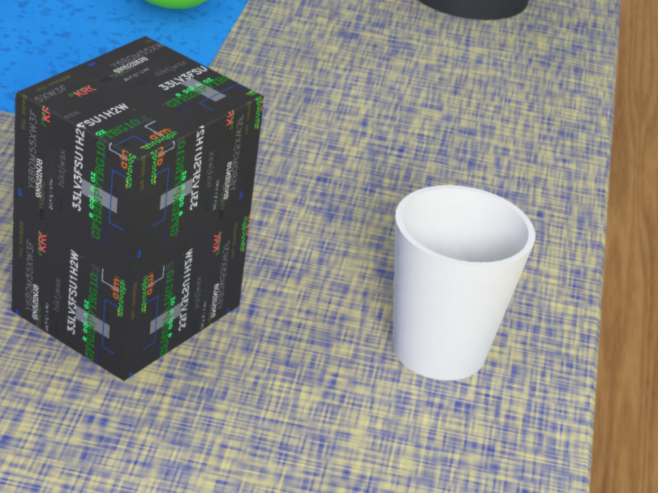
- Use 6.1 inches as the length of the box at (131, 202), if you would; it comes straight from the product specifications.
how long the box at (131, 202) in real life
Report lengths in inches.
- 6.1 inches
